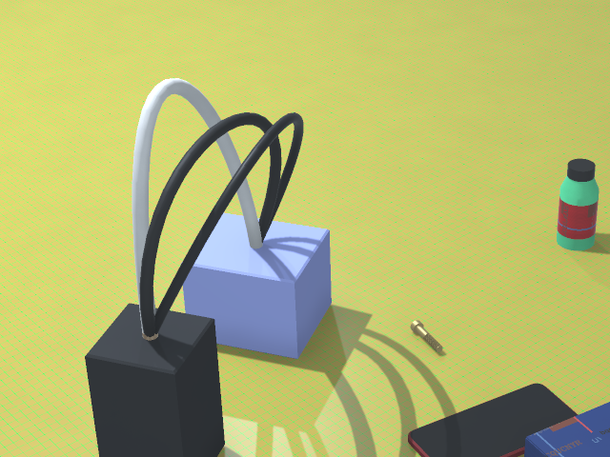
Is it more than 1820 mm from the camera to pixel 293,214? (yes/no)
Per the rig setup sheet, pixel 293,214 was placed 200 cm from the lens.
Yes
